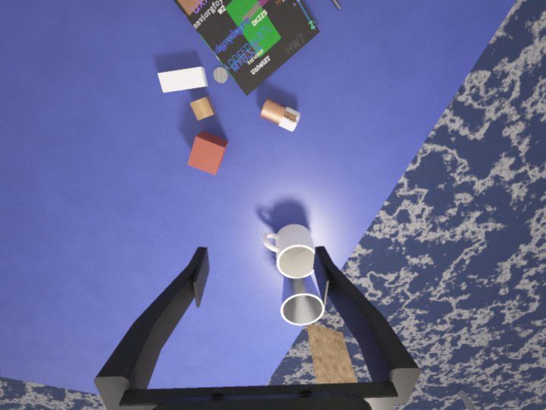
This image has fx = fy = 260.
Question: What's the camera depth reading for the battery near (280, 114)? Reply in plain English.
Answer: Somewhere near 41.8 centimeters.

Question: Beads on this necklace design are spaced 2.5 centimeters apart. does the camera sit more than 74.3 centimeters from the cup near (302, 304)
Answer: No.

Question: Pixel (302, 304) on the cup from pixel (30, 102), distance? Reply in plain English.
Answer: roughly 62.7 centimeters

